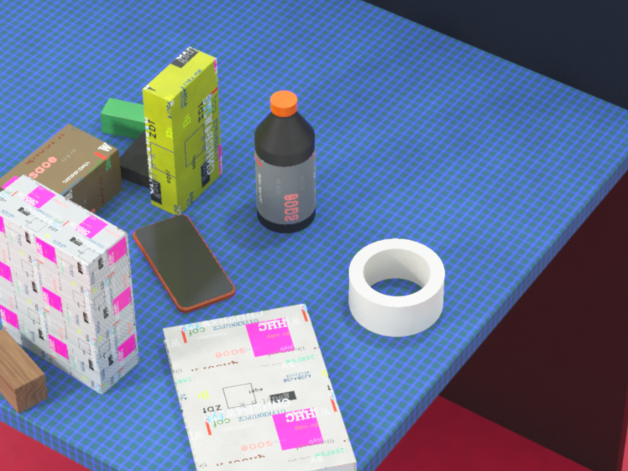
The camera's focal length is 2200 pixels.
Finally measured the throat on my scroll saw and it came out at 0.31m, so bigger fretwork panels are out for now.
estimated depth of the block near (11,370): 2.37m.
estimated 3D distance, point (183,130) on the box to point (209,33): 0.35m.
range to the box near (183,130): 2.52m.
